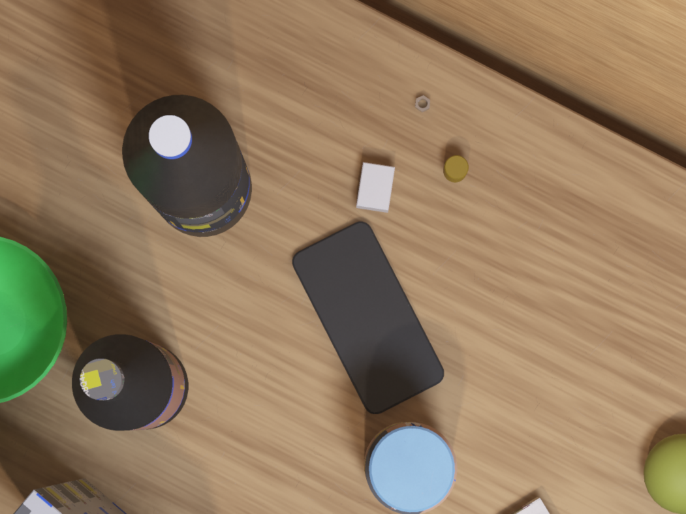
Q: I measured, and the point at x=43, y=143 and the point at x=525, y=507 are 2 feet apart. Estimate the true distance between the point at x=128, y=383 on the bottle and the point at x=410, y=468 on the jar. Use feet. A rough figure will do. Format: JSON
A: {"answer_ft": 1}
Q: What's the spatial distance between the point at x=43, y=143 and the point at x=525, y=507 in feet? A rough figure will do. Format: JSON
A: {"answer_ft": 2}
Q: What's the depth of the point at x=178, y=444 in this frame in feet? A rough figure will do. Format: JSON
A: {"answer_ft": 6}
